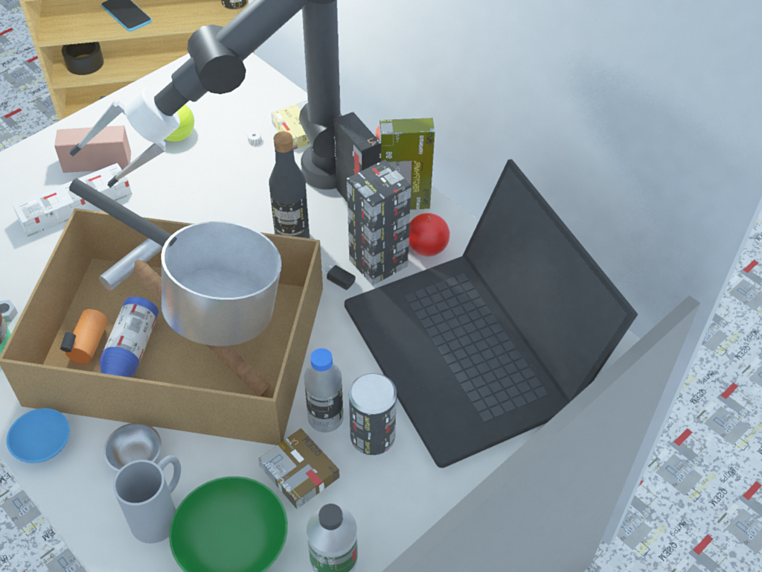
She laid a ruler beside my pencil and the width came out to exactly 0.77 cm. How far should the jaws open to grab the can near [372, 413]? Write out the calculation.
Depth ≈ 135.3 cm
Opposite edges: (350, 414), (395, 414)
Size in the image = 395 − 350 = 45 px
Focal length ≈ 980 px
Actual size = depth × size in the image ÷ focal length = 135.3 × 45 ÷ 980 = 6.2 cm
